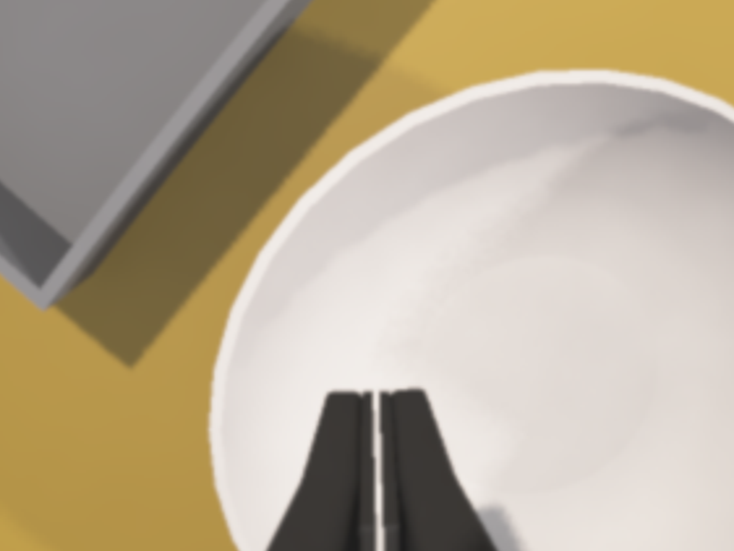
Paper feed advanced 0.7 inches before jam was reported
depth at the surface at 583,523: 10.8 inches
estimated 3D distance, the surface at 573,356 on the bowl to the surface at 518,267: 1.4 inches
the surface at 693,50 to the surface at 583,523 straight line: 6.2 inches
